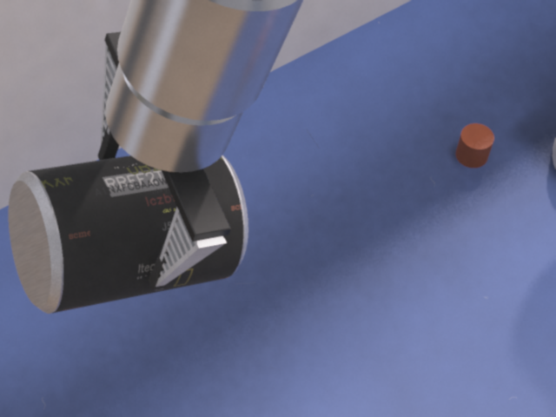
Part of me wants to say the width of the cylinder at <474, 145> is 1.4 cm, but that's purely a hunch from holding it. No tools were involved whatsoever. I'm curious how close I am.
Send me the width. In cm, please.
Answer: 2.7 cm.
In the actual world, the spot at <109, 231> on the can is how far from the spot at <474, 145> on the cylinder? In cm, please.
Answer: 50.5 cm.
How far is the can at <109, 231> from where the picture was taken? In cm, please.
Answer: 62.3 cm.
